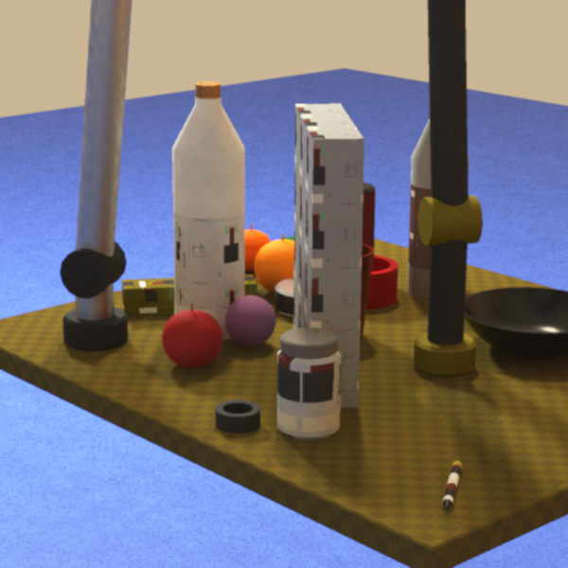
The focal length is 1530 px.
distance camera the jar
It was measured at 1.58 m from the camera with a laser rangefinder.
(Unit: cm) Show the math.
Distance ≈ 158.0 cm (your figure)
There's nothing to calculate: the depth is 158.0 cm.
